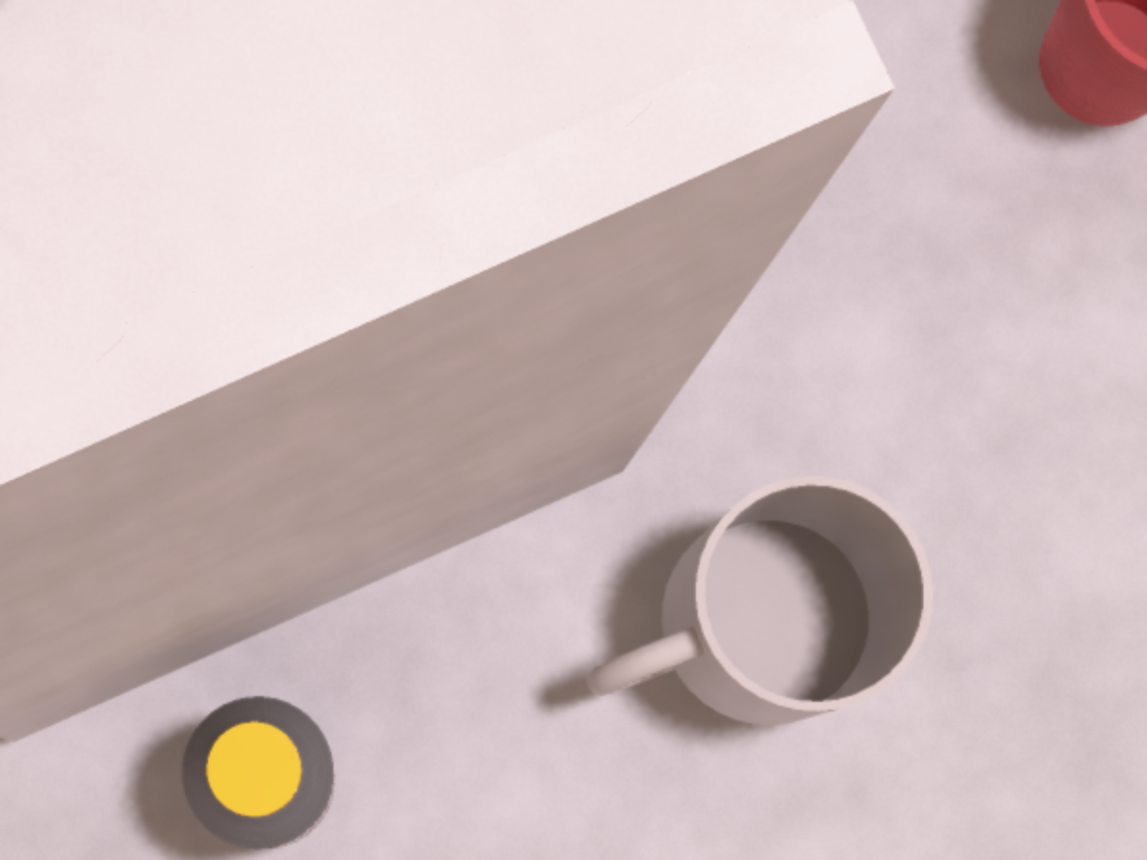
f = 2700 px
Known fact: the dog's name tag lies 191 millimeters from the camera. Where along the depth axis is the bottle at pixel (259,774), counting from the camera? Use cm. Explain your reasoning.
True size ≈ 5.0 cm
Opposite edges: (182, 772), (334, 772)
Size in pixels = 334 - 182 = 152 px
Depth = focal length × true size / size in pixels = 2700 × 5.0 / 152 = 88.8 cm
